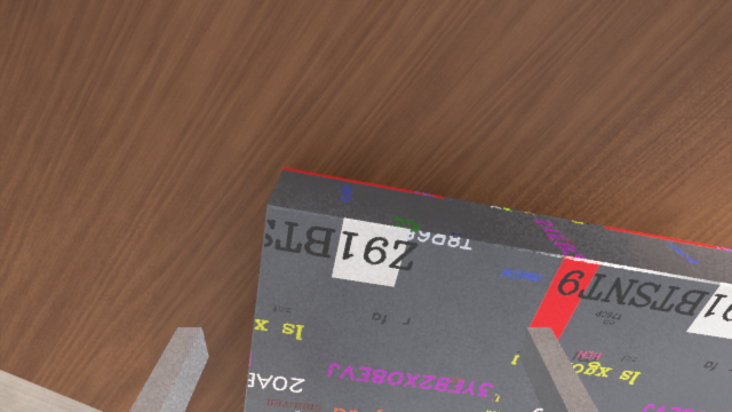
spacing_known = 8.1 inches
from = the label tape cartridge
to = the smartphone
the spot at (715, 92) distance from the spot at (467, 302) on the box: 6 inches
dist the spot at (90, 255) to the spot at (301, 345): 5 inches
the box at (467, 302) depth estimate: 7 inches
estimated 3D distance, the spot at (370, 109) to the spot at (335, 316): 4 inches
